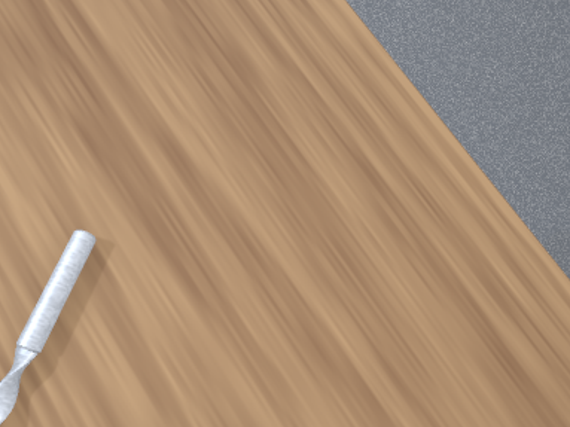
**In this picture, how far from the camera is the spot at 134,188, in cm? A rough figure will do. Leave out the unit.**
16

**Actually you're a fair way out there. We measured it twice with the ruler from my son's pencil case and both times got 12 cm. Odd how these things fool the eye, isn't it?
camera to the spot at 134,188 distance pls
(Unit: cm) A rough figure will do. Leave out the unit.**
12

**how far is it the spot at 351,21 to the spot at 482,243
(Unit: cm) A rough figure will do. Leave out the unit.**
6

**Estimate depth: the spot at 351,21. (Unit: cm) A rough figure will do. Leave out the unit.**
15

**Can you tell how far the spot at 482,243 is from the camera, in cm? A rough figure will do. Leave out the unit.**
13

